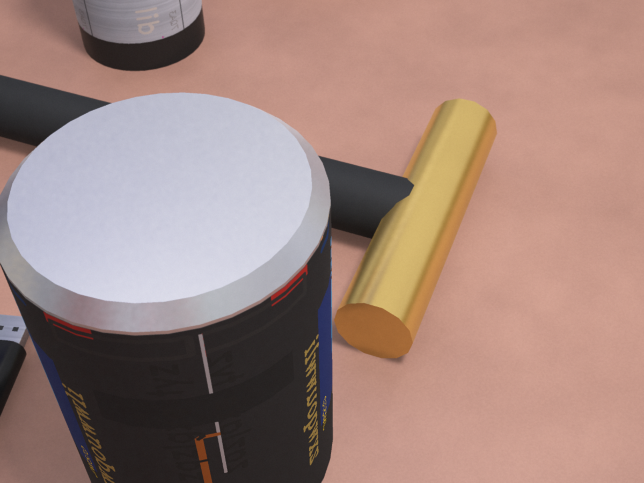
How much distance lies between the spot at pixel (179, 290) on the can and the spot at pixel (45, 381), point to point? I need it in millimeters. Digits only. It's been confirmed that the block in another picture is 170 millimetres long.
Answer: 138
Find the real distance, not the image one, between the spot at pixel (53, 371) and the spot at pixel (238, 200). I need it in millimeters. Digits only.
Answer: 57
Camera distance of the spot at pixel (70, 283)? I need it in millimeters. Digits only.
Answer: 176
